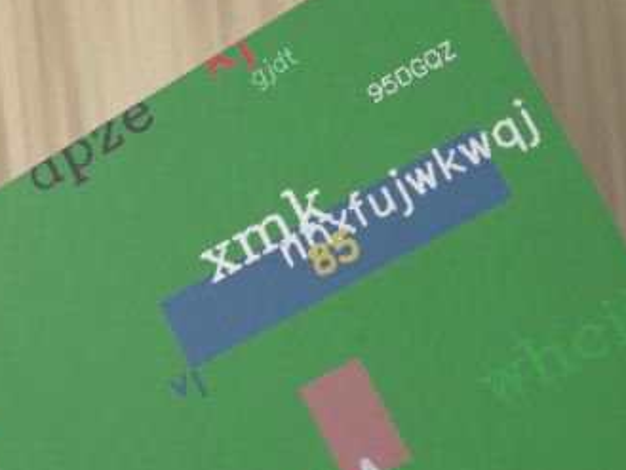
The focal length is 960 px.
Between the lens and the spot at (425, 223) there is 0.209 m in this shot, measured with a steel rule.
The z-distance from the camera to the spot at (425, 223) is 0.209 m.
